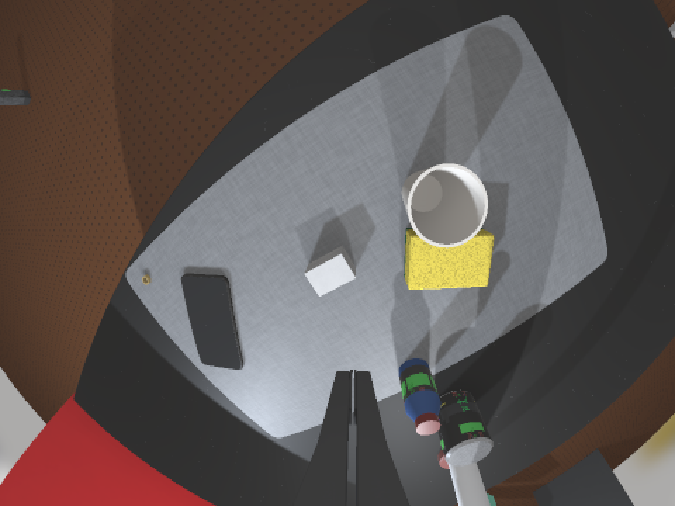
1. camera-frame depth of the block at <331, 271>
12.9 inches, roughly.
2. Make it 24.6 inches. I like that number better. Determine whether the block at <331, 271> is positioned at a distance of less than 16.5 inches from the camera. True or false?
True
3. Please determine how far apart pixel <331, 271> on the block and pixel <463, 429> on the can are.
Roughly 11.5 inches in a straight line.
